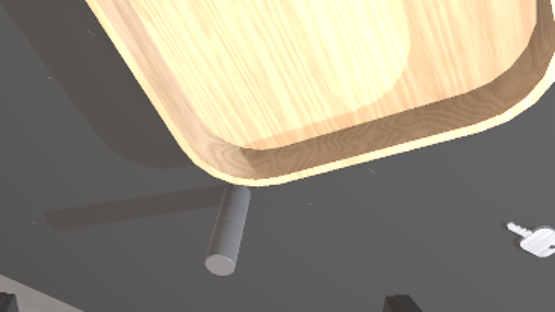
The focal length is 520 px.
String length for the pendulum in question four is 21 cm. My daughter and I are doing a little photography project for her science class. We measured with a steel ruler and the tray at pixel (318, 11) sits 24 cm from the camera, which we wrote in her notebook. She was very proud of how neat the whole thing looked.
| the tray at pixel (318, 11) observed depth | 24 cm. |
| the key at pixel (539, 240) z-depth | 31 cm. |
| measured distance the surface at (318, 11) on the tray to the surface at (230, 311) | 24 cm. |
